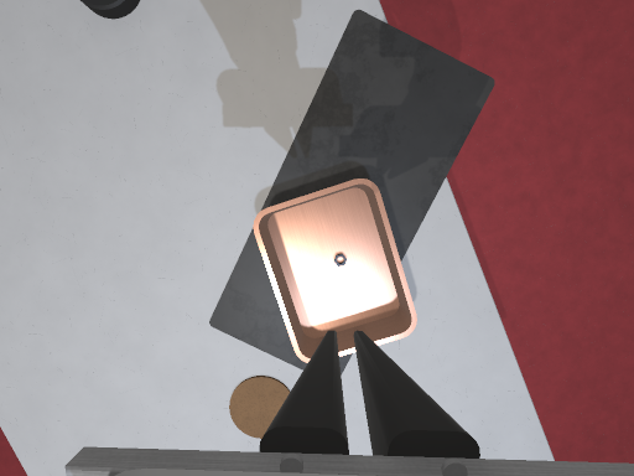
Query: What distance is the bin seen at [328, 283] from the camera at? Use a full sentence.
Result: The camera sees the bin seen at [328, 283] at a depth of 43 cm.
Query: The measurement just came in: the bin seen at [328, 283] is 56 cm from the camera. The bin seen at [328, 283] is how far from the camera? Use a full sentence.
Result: Seen from the camera, the bin seen at [328, 283] lies at a depth of 56 cm.
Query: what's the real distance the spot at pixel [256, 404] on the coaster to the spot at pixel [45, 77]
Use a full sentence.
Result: Between the spot at pixel [256, 404] on the coaster and the spot at pixel [45, 77], the distance is 74.7 cm.
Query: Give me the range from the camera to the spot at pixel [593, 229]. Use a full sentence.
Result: The spot at pixel [593, 229] is at a depth of 149.6 cm.
